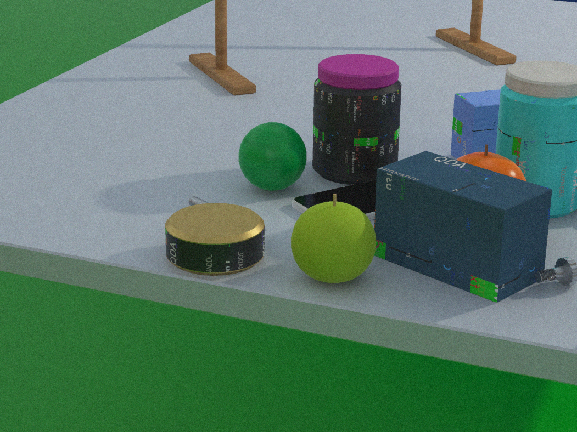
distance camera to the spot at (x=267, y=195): 124.9 centimetres
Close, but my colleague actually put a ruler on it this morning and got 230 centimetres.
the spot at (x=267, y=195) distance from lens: 230 centimetres
